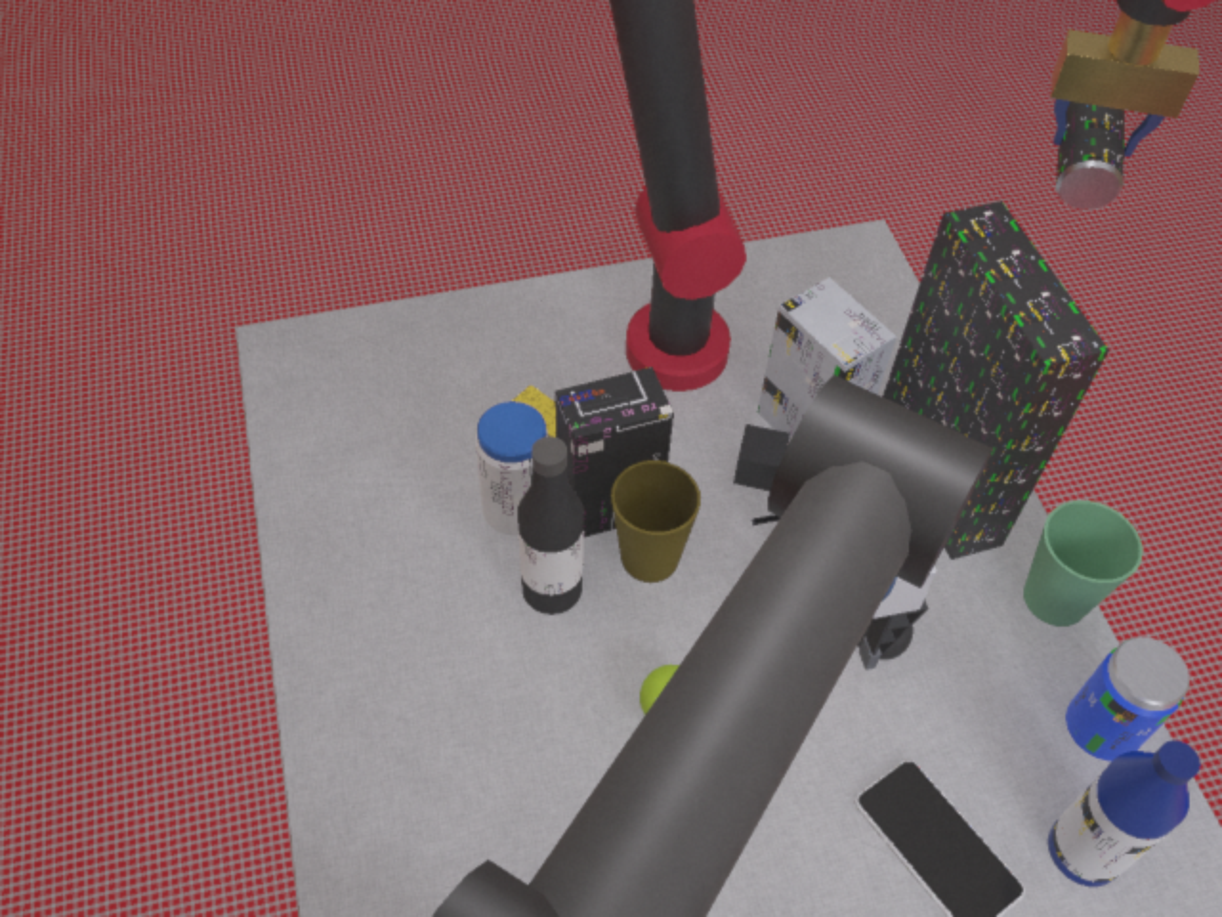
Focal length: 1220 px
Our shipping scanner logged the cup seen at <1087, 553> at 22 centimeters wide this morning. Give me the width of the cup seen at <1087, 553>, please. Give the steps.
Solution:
Physical size = 22.0 cm, as given
So the width is 22.0 cm.
